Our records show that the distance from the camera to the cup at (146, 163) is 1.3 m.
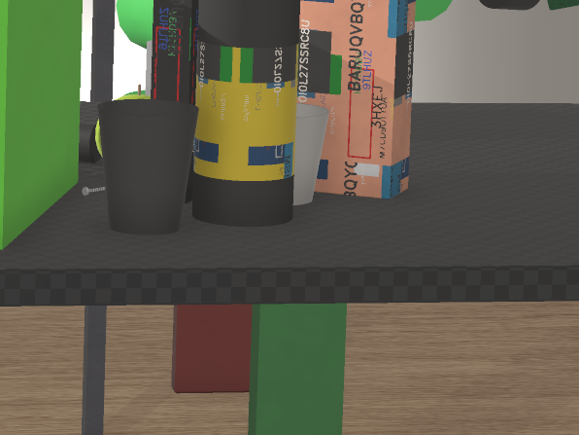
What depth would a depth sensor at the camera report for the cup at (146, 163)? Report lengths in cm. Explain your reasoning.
Distance from the camera ≈ 130.0 cm (from the question)
Answer: 130.0 cm
